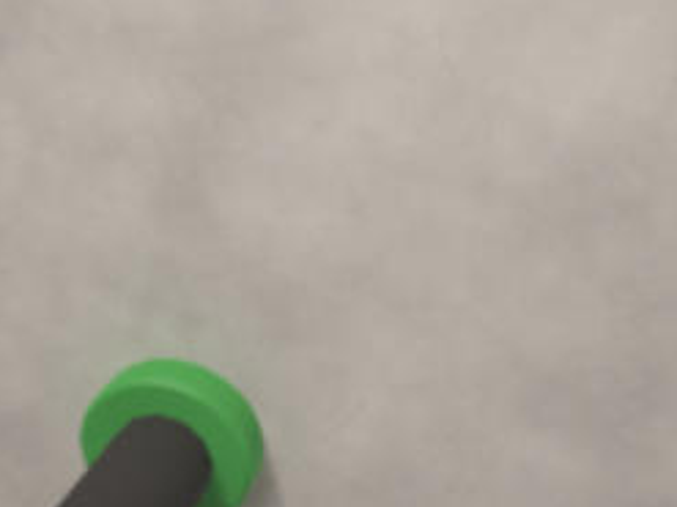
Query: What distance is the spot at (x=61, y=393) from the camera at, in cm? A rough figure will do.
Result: about 52 centimetres
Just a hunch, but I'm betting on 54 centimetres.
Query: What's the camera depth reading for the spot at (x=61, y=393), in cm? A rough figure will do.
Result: about 52 centimetres
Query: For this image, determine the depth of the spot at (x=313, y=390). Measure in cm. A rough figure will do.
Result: about 48 centimetres
